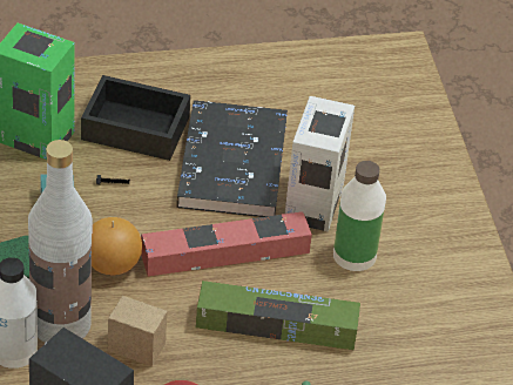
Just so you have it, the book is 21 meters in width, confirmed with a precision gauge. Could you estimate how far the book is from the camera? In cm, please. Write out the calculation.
21 meters can't be right, so I'll go by the picture.
Actual size ≈ 13.2 cm
Endpoints: (184, 153), (281, 164)
Apparent size = √((281 - 184)² + (164 - 153)²) = 98 px
Focal length ≈ 1970 px
Depth = focal length × actual size / apparent size = 1970 × 13.2 / 98 = 265.3 cm
